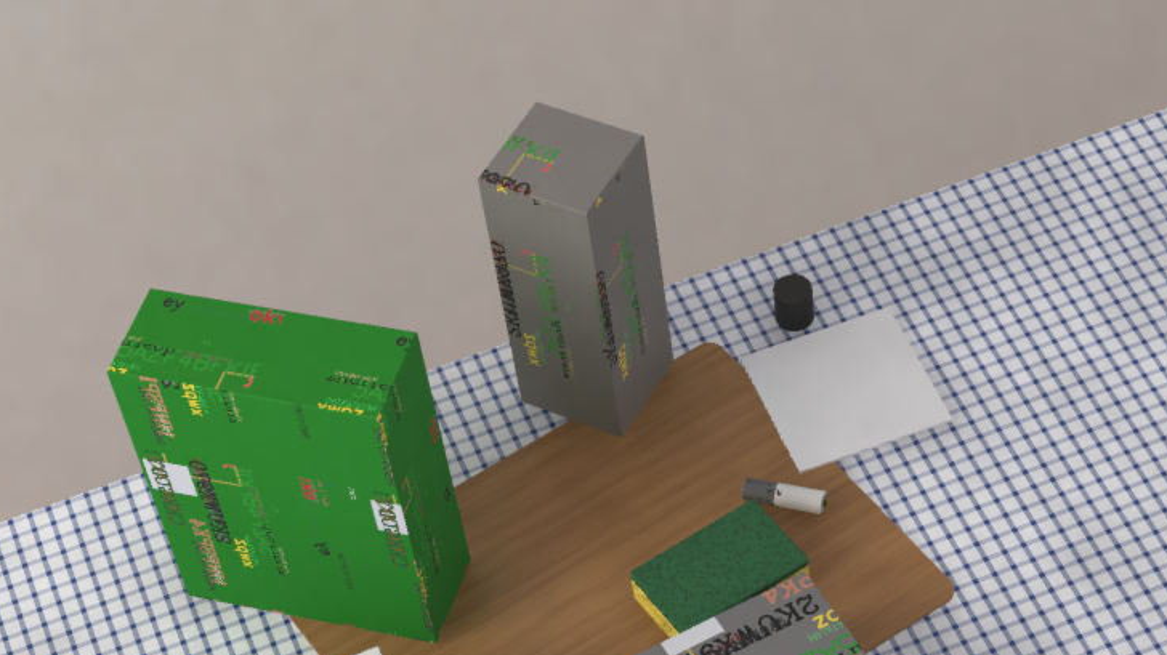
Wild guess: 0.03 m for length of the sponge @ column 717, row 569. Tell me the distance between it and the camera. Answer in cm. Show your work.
Real size ≈ 9.4 cm
Opposite edges: (650, 613), (784, 535)
Apparent size = sqrt((784 - 650)^2 + (613 - 535)^2) = 155 px
Focal length ≈ 2960 px
Distance from the camera = focal length * real size / apparent size = 2960 * 9.4 / 155 = 179.5 cm
